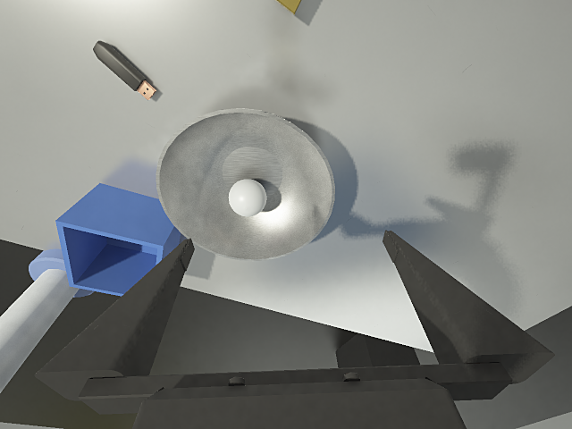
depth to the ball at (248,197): 27 centimetres
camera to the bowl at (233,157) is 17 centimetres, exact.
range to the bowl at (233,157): 17 centimetres
